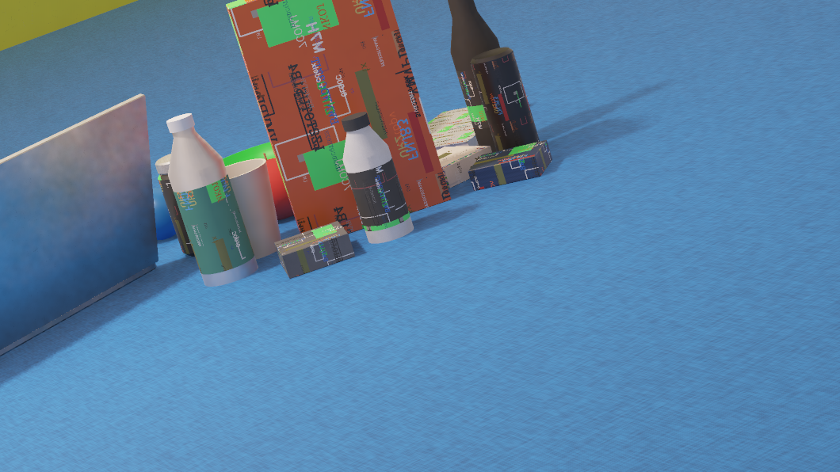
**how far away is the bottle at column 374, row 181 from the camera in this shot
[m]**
2.28 m.

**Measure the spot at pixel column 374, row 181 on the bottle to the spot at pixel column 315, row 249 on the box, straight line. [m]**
0.1 m.

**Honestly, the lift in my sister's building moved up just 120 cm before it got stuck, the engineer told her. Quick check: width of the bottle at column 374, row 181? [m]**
0.05 m.

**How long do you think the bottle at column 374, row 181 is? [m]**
0.15 m.

